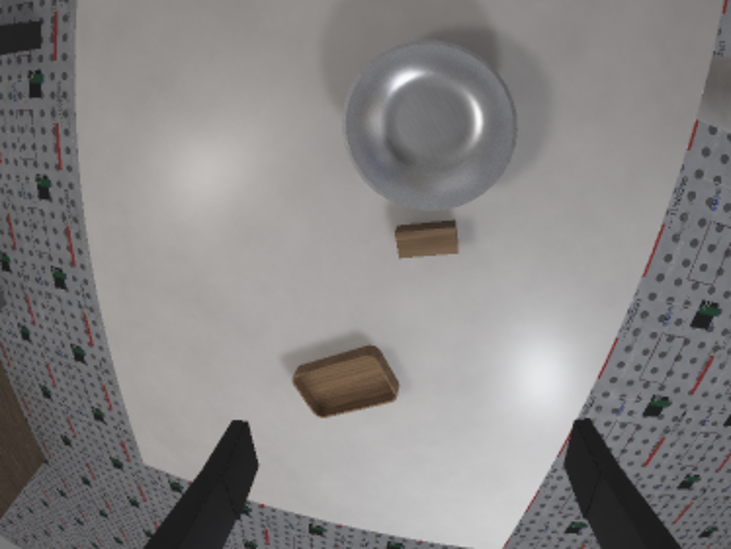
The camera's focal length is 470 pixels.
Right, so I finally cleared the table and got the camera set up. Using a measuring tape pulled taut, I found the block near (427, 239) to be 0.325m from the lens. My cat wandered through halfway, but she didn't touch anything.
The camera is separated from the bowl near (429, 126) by 0.299m.
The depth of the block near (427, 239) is 0.325m.
